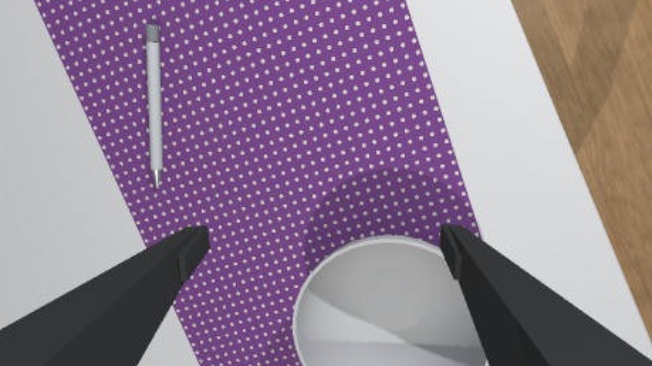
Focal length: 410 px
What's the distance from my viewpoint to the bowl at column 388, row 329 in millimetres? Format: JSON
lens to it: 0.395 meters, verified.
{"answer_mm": 395}
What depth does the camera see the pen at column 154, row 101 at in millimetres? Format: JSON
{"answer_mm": 382}
